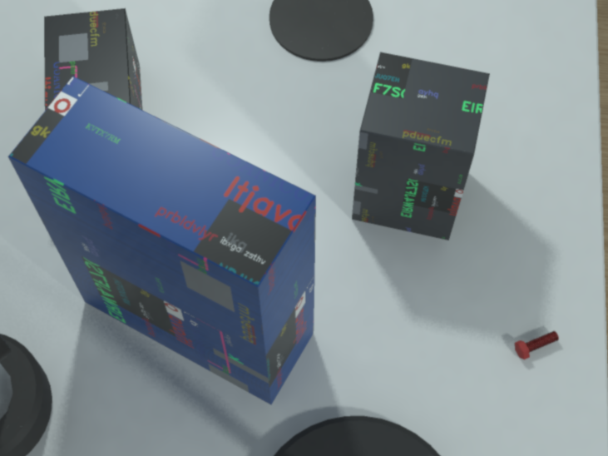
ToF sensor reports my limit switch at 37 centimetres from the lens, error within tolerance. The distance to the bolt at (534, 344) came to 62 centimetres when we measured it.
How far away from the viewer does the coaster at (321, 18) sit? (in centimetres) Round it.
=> about 74 centimetres
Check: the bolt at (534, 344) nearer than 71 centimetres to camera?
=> yes
